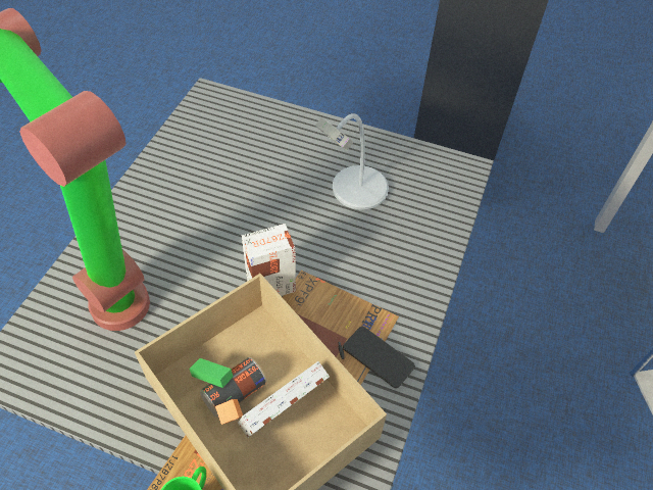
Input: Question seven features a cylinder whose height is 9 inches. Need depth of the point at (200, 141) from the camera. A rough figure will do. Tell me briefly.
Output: Close to 70 inches.
